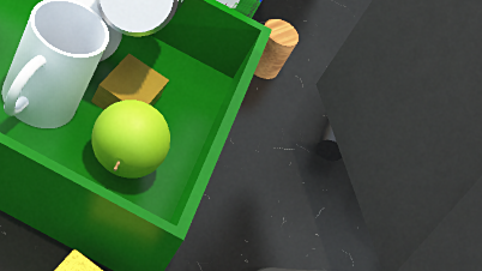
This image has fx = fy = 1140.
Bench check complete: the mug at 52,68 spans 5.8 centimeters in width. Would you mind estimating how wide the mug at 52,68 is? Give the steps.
Physical size ≈ 5.8 cm (your figure)
No estimate is needed, so the answer is 5.8 cm.
